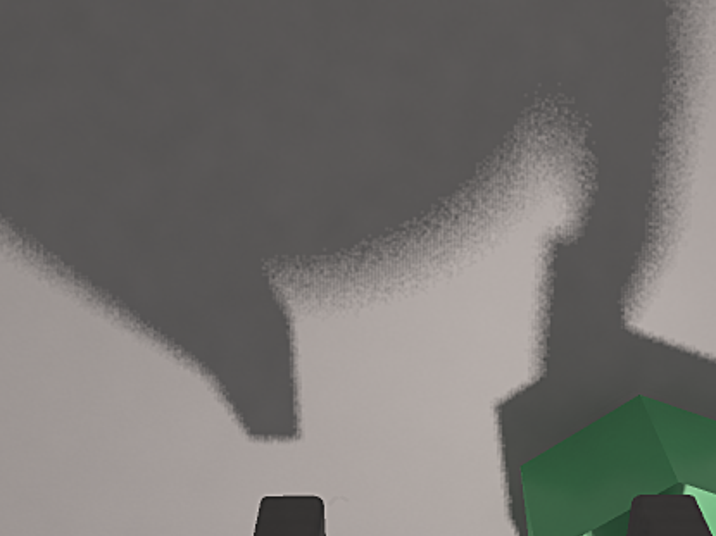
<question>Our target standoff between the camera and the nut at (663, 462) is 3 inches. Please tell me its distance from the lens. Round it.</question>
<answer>Approximately 4 inches</answer>
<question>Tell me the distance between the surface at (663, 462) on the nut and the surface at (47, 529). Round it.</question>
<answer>Approximately 4 inches</answer>
